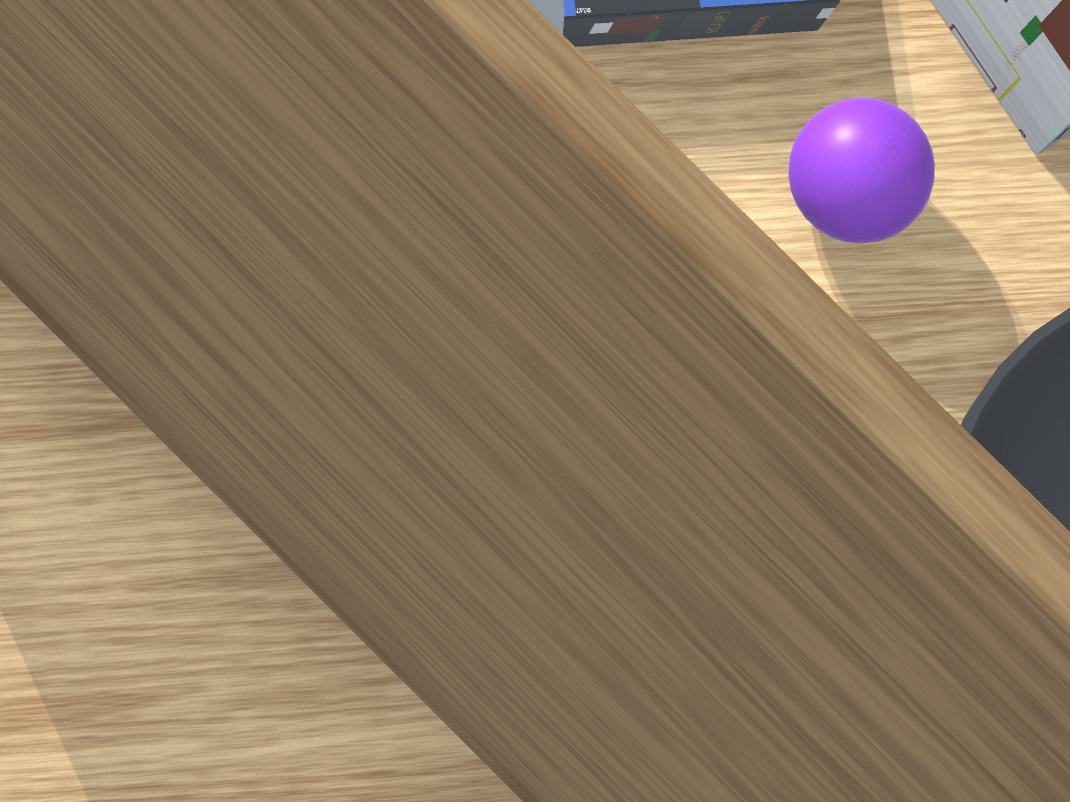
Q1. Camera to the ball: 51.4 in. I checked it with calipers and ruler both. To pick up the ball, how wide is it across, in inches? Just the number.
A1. 1.9

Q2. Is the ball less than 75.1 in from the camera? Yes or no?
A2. Yes.

